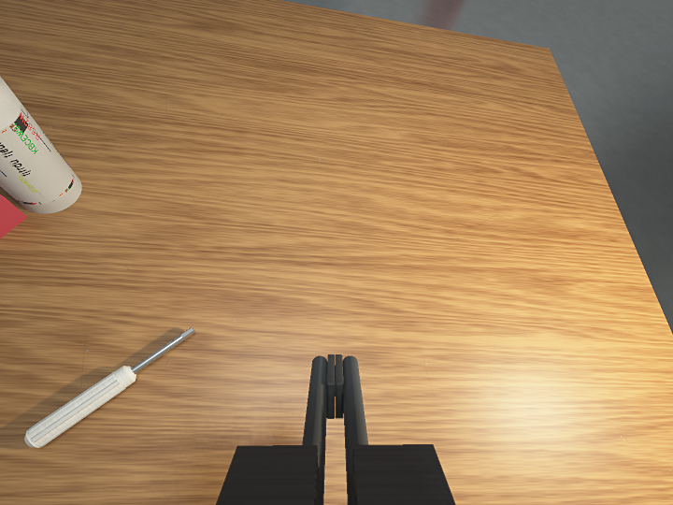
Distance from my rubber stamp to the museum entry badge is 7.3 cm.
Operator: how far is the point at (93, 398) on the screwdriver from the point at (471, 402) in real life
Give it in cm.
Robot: 30
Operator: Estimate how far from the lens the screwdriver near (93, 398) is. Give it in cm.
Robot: 25
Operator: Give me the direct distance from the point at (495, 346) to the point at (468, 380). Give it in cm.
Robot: 4.6
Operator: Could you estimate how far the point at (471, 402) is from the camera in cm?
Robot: 30.8
